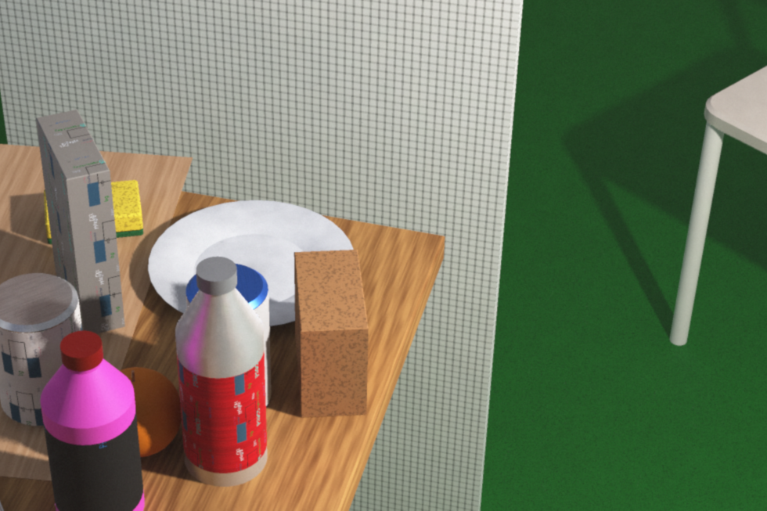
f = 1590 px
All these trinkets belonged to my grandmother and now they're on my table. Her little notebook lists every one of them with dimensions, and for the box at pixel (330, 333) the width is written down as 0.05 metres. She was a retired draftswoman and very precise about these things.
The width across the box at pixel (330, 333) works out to 0.05 metres.
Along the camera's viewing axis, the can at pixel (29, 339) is 1.08 metres out.
